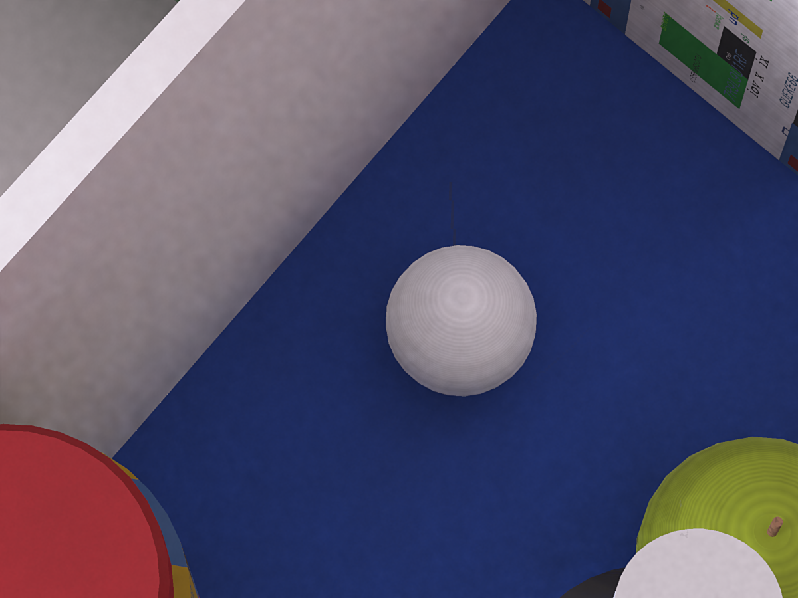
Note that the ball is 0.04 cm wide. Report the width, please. About 0.04 m, going by the photo. Is 0.04 cm a typo?
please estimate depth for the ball approx. 0.7 m
